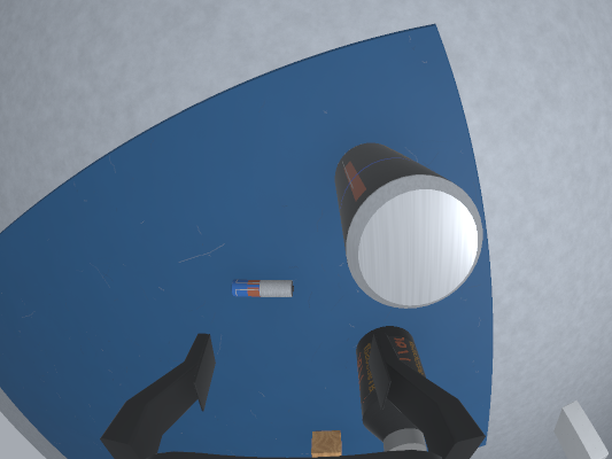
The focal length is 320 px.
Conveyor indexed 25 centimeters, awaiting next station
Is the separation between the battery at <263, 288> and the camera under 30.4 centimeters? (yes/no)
yes
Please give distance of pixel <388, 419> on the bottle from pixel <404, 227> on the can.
approximately 16.3 centimeters
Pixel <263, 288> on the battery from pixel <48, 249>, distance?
approximately 25 centimeters
